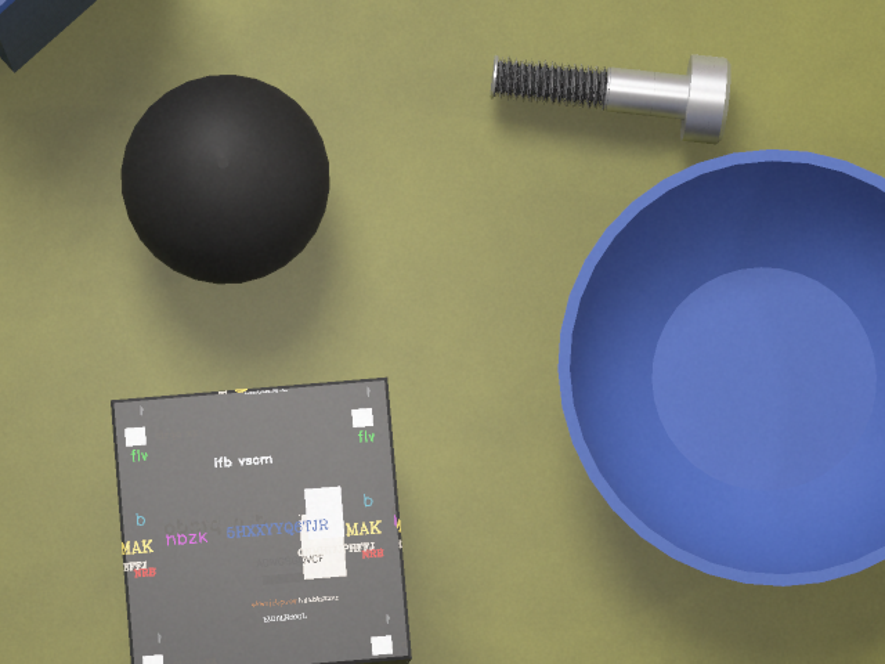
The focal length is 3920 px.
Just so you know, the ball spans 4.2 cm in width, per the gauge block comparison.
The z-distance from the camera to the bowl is 82.2 cm.
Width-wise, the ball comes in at 4.2 cm.
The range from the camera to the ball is 78.7 cm.
